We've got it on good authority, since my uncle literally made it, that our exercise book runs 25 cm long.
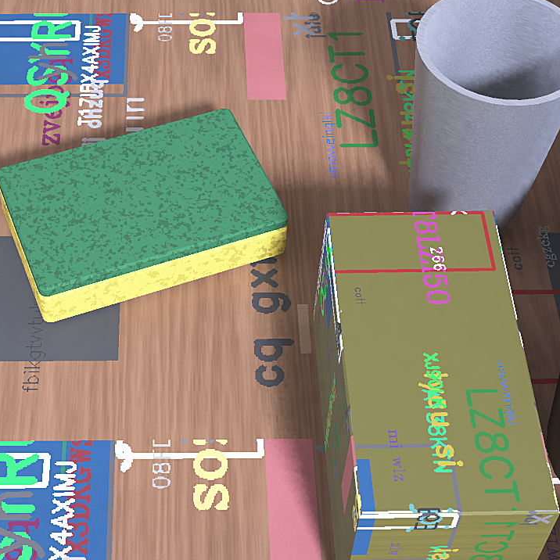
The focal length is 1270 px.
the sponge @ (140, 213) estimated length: 11 cm
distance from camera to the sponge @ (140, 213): 53 cm
